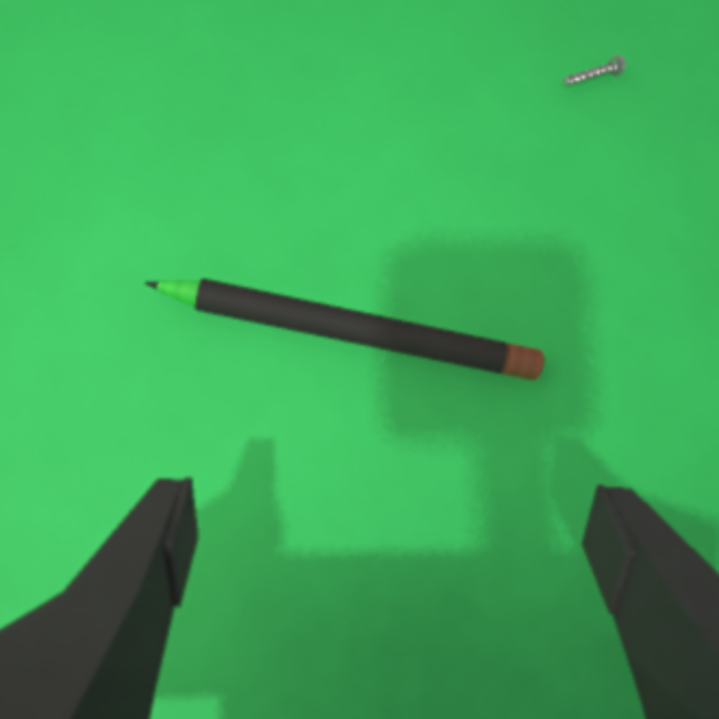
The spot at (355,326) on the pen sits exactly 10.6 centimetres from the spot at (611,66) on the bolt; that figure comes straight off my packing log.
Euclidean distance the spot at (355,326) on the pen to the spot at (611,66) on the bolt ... 10.6 centimetres
